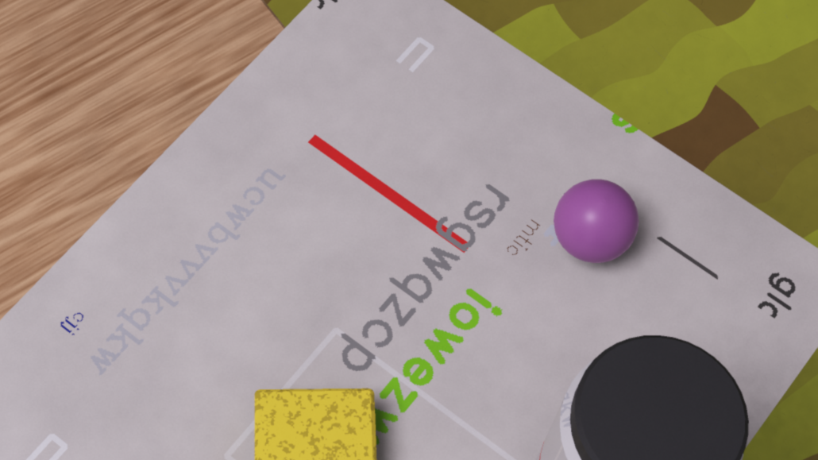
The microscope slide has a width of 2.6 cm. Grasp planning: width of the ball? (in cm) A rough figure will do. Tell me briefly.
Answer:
About 4 cm.
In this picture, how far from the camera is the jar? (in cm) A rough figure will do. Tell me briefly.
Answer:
Somewhere near 64 cm.
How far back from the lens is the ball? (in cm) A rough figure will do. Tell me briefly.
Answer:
The ball sits about 79 cm away.
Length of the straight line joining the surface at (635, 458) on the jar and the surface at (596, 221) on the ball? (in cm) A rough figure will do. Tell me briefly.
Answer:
Roughly 18 cm in a straight line.
